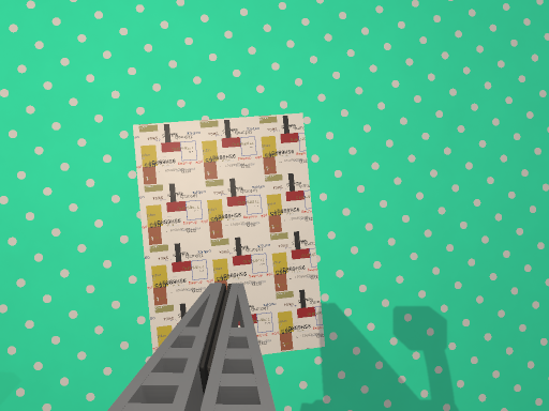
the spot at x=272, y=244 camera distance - 31.8 centimetres.
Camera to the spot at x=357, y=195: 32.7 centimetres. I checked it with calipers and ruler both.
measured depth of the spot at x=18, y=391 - 29.8 centimetres.
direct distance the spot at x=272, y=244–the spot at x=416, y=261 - 18.8 centimetres.
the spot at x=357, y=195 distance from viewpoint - 32.7 centimetres.
